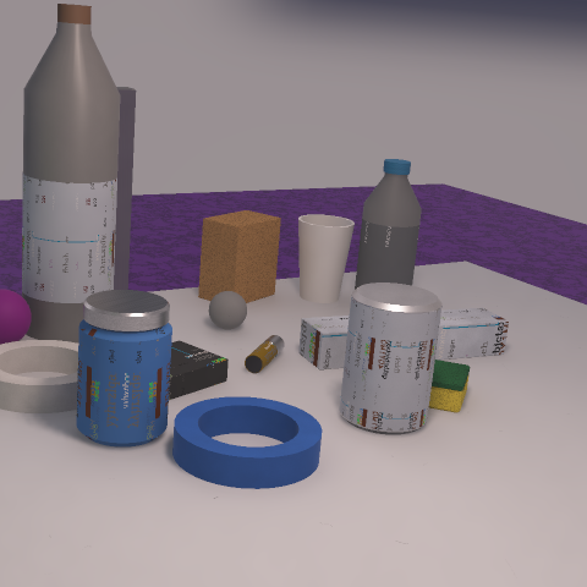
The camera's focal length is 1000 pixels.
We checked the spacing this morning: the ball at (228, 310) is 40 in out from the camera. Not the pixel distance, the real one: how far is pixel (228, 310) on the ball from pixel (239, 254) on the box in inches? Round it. 4 in
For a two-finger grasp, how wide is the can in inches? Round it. 3 in wide.
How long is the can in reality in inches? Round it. It's 5 in long.
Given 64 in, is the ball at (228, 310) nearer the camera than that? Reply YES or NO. YES
